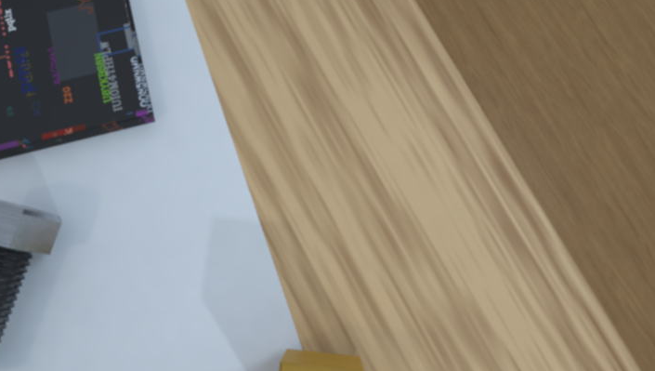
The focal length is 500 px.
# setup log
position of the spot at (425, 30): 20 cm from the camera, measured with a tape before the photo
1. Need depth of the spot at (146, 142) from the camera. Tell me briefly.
19.3 cm from the camera.
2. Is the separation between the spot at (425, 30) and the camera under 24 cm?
yes
